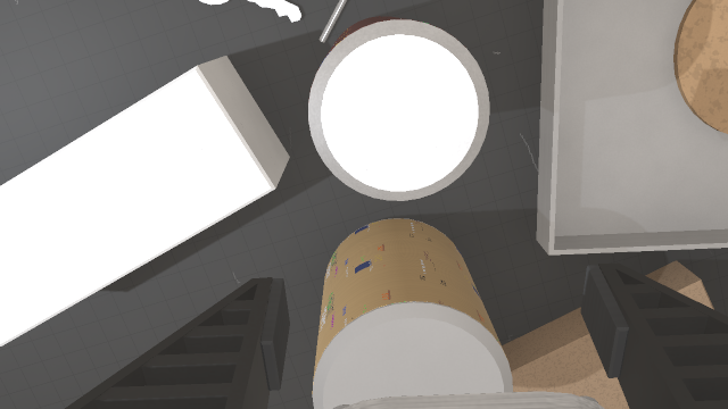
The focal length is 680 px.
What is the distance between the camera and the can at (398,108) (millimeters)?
194
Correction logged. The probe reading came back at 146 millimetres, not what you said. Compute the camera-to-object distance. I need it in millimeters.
146
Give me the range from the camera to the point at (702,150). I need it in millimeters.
250
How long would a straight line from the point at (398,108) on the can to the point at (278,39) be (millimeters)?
108
